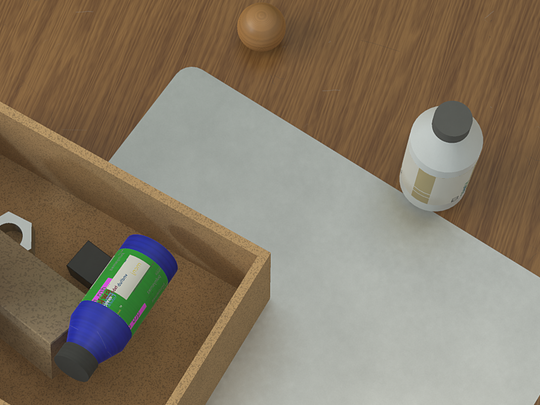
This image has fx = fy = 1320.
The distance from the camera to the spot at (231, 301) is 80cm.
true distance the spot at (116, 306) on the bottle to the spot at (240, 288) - 8cm
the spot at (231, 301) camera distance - 80cm
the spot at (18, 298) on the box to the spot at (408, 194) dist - 28cm
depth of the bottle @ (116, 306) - 80cm
